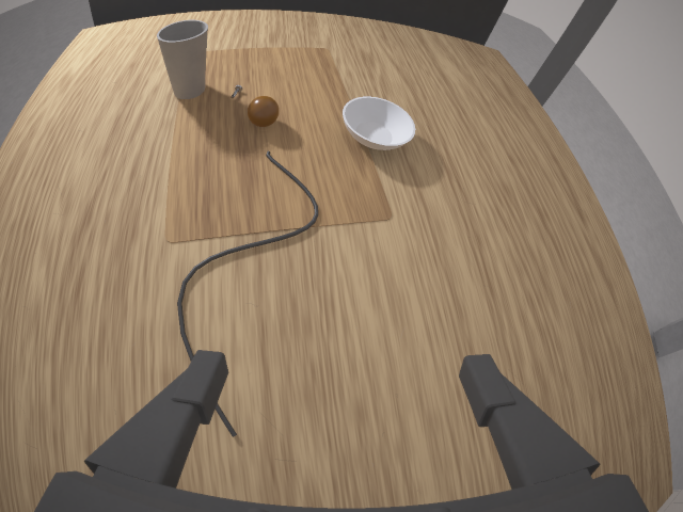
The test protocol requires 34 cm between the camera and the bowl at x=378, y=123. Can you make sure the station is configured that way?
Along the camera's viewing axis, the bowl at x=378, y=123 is 46 cm out.
